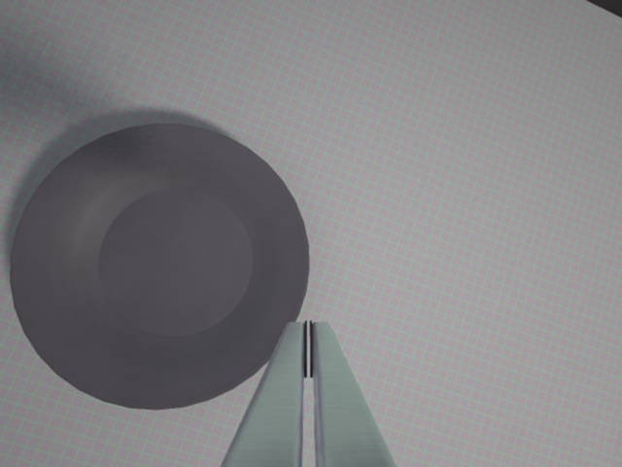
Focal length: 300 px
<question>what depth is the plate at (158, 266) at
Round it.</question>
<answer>Estimated at 9 inches.</answer>
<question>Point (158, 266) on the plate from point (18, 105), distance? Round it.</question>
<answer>That's roughly 6 inches.</answer>
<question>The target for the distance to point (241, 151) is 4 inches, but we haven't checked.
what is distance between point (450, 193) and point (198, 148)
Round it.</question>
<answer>8 inches</answer>
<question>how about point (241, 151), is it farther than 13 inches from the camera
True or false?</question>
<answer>false</answer>
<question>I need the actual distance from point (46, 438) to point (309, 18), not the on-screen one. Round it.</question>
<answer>I'd say 15 inches.</answer>
